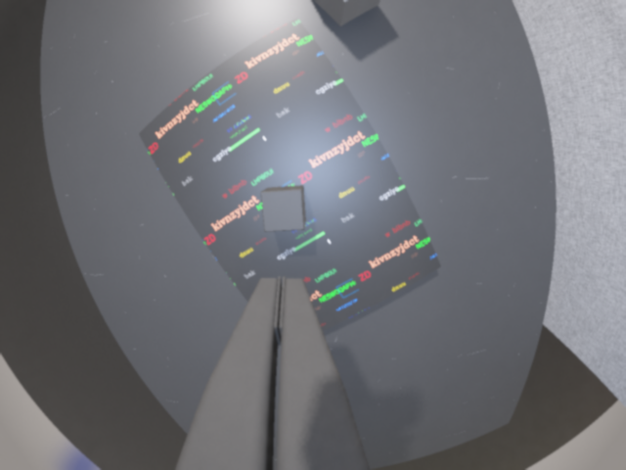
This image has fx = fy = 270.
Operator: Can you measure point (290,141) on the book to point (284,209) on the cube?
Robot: 50 mm
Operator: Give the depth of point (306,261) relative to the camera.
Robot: 200 mm
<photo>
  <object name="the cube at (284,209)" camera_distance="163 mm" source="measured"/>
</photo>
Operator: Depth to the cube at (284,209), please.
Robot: 163 mm
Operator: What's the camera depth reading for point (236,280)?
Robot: 206 mm
